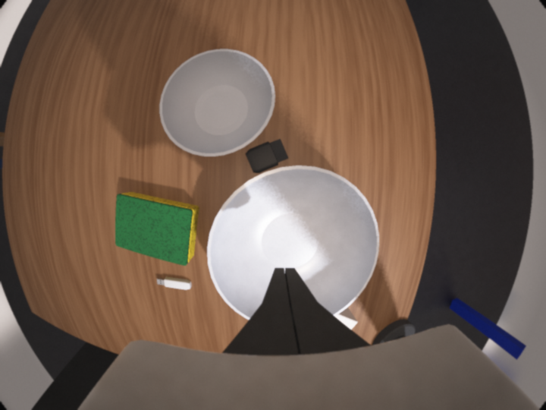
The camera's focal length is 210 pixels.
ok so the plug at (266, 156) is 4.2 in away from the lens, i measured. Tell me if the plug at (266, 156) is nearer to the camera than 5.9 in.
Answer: yes
